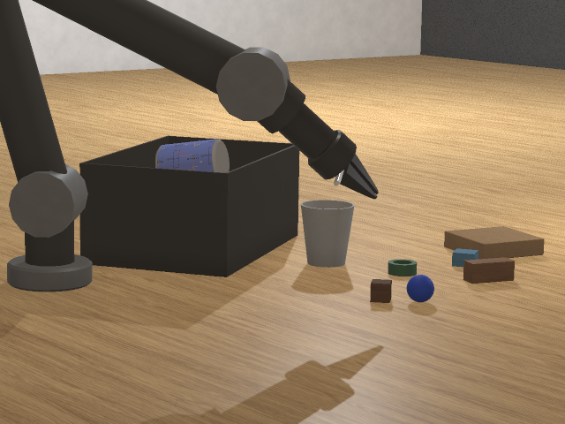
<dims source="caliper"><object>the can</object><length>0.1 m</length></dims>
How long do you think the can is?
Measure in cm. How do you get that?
Real size ≈ 10.0 cm (given)
No estimate is needed, so the answer is 10.0 cm.
